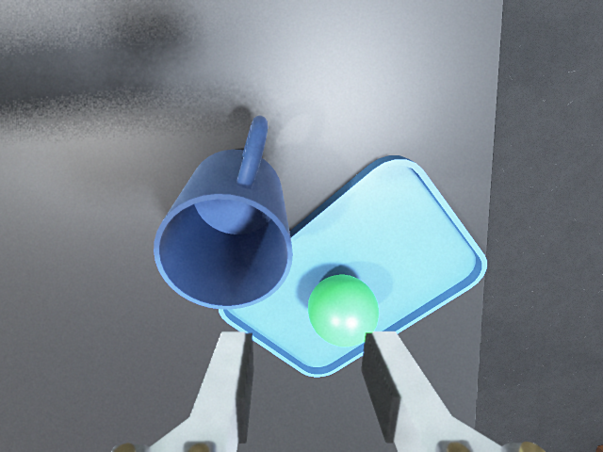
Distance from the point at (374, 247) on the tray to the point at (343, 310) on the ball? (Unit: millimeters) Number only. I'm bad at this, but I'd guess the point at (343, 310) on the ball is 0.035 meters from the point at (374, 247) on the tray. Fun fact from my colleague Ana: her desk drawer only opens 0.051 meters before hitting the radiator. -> 76
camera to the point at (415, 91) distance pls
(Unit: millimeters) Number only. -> 240
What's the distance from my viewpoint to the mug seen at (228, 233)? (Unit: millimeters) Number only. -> 272
